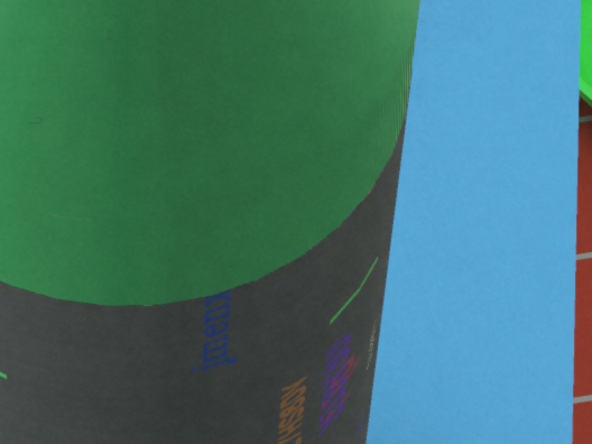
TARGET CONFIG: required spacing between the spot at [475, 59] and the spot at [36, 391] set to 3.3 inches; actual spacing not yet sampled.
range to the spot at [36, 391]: 18.5 inches.
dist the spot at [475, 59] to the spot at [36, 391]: 6.5 inches.
